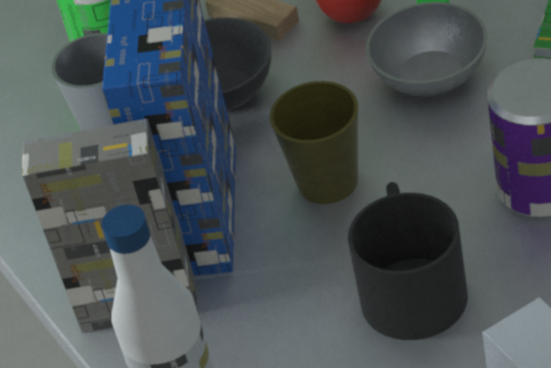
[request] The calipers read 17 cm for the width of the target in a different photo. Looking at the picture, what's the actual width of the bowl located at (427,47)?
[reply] I'd put it at 10 cm.
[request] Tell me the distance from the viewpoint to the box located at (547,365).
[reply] Somewhere near 132 cm.
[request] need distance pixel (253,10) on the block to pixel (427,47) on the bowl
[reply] Roughly 17 cm.
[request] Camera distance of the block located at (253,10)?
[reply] Close to 168 cm.
